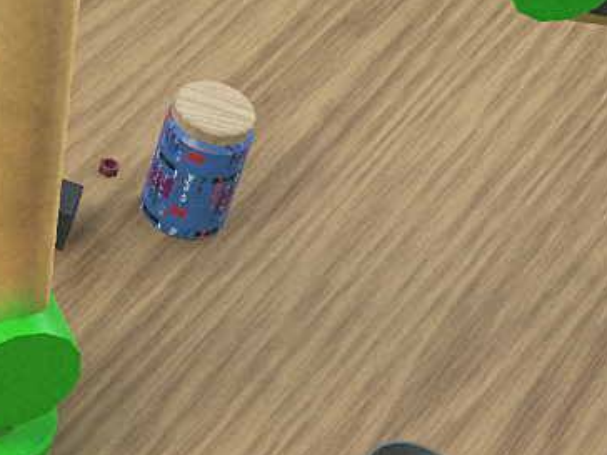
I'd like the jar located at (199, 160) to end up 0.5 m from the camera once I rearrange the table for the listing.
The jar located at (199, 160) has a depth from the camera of 2.33 m.
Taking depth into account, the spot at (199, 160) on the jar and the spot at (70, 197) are 0.11 m apart.
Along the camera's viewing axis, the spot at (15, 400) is 2.06 m out.
